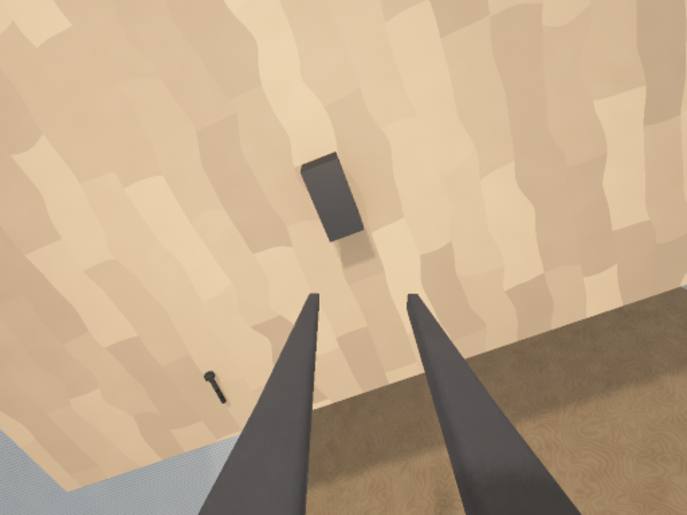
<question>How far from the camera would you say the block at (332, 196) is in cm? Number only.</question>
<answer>23.8</answer>
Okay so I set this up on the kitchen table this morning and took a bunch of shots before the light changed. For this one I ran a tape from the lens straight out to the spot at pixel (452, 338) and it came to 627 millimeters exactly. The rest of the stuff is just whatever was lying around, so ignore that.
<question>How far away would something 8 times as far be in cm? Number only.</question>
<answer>501.6</answer>
